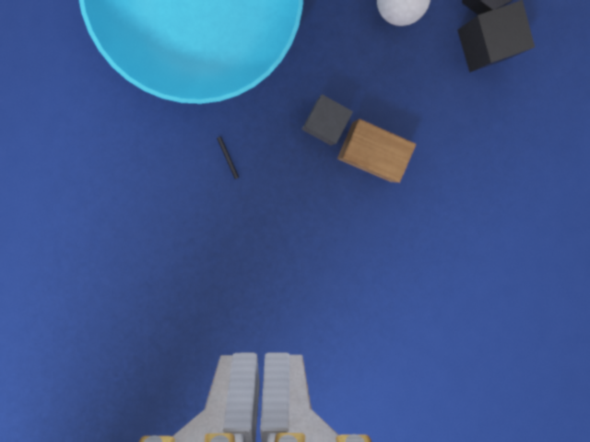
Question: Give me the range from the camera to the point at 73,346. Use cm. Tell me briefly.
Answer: I'd estimate 40.7 cm.

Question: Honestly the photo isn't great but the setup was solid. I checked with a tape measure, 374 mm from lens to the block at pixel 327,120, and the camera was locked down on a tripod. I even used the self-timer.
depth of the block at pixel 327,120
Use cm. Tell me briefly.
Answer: It's 37.4 cm.

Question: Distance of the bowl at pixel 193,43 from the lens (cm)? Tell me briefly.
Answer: 38.3 cm.

